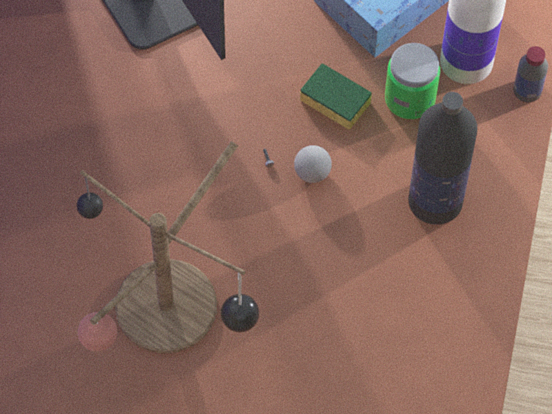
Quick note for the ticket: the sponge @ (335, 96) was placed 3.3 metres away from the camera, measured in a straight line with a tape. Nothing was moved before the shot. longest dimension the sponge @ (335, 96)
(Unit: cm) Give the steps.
Depth ≈ 330.0 cm (your figure)
Edges: (308, 79), (362, 112)
Size in the image = sqrt((362 - 308)^2 + (112 - 79)^2) = 63 px
Focal length ≈ 1950 px
Real size = depth * size in the image / focal length = 330.0 * 63 / 1950 = 10.7 cm
